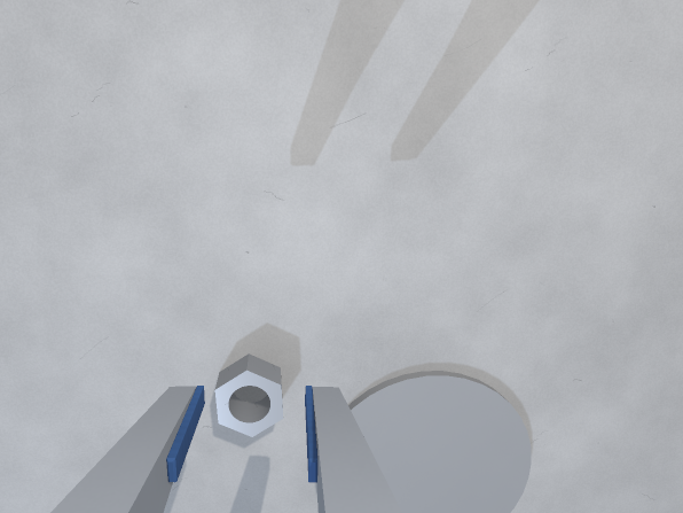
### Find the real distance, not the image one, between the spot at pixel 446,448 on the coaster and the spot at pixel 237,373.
The spot at pixel 446,448 on the coaster and the spot at pixel 237,373 are 10 centimetres apart.

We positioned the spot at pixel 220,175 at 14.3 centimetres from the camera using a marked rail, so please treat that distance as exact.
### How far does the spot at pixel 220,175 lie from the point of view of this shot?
The spot at pixel 220,175 has a depth from the camera of 14.3 centimetres.

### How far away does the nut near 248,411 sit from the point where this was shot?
The depth of the nut near 248,411 is 16.1 centimetres.

